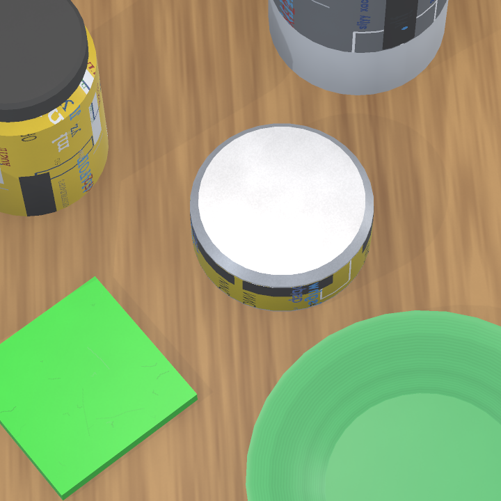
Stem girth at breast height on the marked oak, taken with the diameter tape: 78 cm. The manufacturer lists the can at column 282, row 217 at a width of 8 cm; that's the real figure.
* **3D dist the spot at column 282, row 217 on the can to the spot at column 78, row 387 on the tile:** 11 cm.
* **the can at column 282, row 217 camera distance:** 96 cm.
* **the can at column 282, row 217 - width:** 8 cm.
